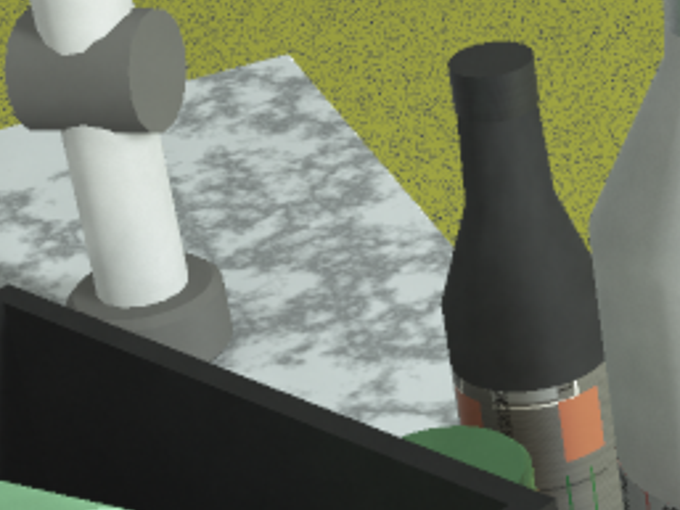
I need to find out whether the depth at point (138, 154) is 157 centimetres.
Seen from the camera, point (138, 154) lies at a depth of 118 centimetres.
